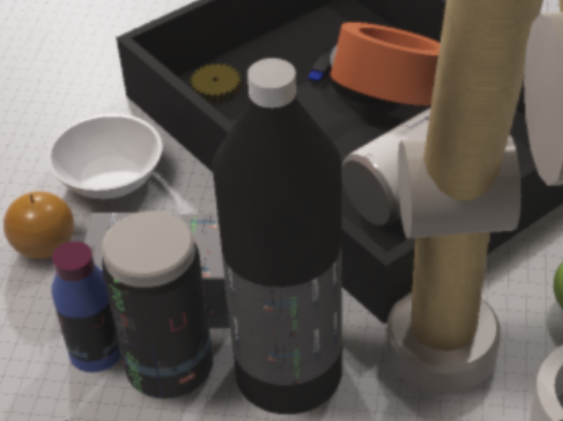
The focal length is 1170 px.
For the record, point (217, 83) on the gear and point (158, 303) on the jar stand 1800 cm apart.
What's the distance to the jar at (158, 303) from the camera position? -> 85.9 cm.
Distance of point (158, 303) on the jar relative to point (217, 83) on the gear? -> It looks closer to 40.1 cm, so I'd double-check that 1800 cm.
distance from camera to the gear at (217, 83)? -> 120.8 cm.
